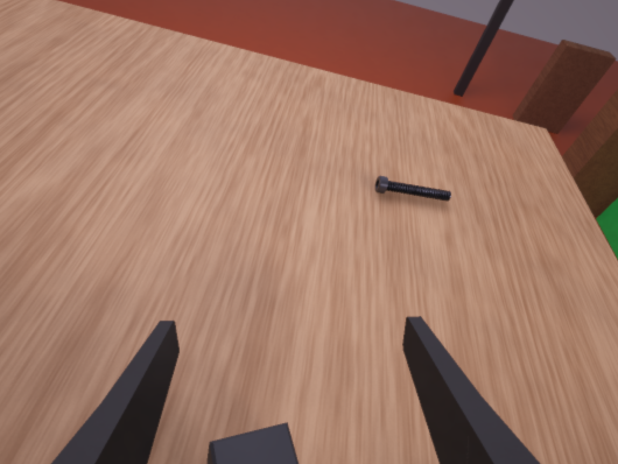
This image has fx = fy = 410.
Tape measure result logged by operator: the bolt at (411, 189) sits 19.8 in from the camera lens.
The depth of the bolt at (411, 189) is 19.8 in.
